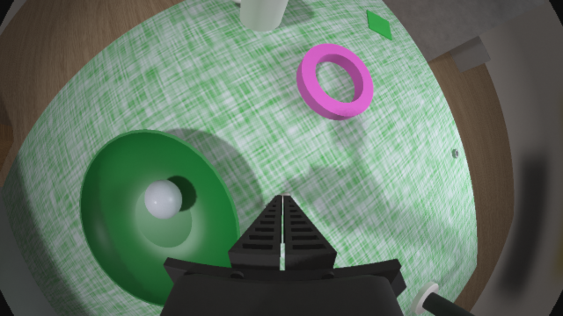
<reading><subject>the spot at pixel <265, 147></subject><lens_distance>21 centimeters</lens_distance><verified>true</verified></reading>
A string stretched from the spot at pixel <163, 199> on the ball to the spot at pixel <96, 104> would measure 17.7 centimeters.
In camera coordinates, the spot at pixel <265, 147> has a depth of 21 centimeters.
